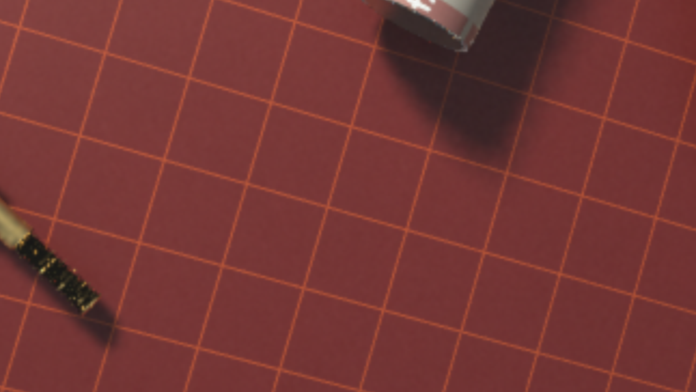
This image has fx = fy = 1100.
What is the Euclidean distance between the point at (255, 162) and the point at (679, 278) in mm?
Just about 129mm.
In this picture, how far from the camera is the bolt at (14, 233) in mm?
Depth: 287mm.
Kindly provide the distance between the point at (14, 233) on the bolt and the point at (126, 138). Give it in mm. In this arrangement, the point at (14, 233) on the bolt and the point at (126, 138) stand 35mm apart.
35mm
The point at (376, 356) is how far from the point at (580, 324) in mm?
It comes to 55mm.
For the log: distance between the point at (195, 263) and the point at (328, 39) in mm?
Straight line: 66mm.
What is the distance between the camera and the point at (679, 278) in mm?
Depth: 296mm.
